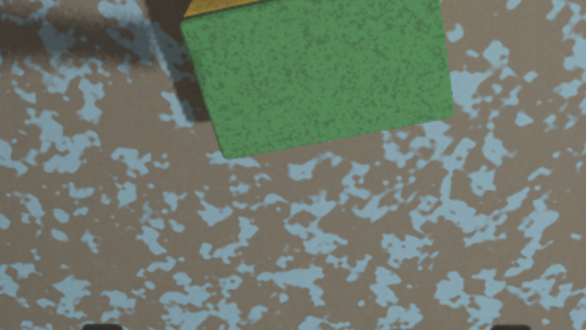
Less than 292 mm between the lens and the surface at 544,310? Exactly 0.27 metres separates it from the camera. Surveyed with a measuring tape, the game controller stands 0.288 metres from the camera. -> yes
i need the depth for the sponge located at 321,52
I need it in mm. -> 184
